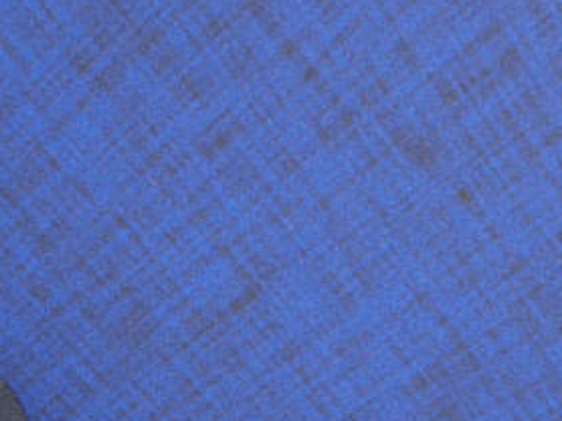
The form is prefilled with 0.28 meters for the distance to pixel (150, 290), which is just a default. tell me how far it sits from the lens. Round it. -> ~0.22 meters.
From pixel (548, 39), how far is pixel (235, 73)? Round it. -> ~0.1 meters.
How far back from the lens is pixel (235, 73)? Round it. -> ~0.21 meters.
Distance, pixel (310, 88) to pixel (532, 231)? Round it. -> ~0.1 meters.
